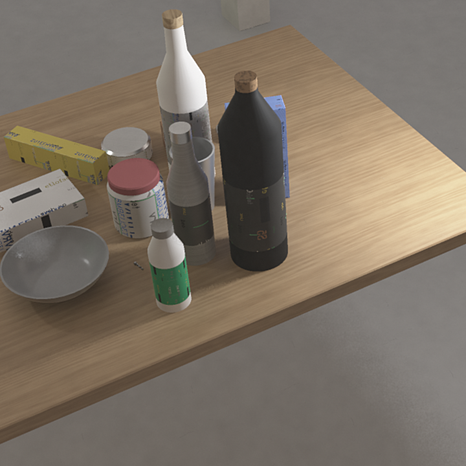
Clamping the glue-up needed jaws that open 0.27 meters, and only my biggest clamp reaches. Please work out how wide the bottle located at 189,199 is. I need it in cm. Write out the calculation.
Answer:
Depth ≈ 140.0 cm
Edges: (168, 196), (208, 190)
Span in the image = √((208 - 168)² + (196 - 190)²) = 40 px
Focal length ≈ 980 px
Physical span = depth × span in the image / focal length = 140.0 × 40 / 980 = 5.7 cm
